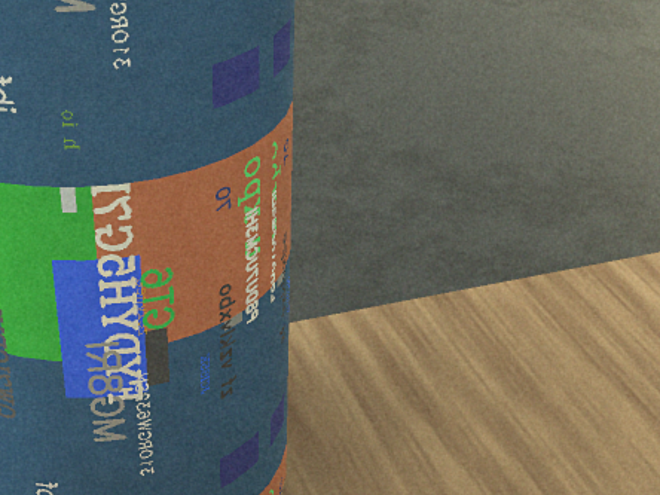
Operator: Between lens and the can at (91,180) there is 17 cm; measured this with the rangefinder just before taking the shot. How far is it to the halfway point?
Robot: Going by the figure you gave, it's 8.5 cm.
